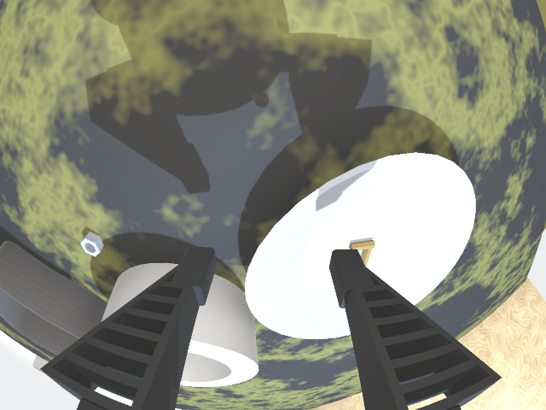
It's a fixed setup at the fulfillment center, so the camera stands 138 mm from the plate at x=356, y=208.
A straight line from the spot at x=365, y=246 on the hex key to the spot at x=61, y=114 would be 209 mm long.
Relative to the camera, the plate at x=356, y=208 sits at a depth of 138 mm.
